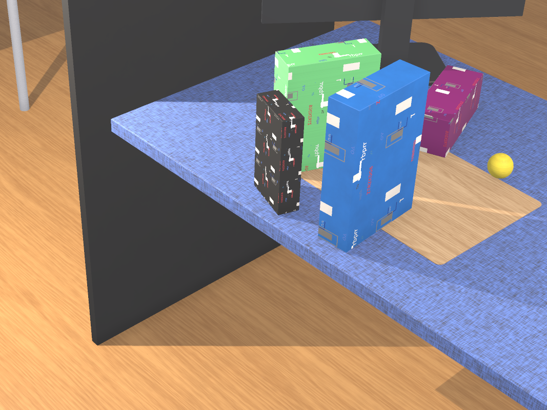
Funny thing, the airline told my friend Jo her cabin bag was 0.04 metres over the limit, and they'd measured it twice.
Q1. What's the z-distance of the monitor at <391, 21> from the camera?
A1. 1.94 metres

